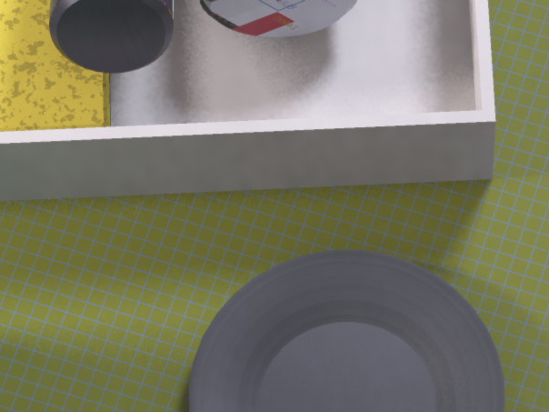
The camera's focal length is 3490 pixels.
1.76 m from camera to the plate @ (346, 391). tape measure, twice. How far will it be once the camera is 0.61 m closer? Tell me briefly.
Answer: Going by the figure you gave, it's 1.15 m.
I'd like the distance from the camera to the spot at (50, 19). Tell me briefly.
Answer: The depth is 1.74 m.
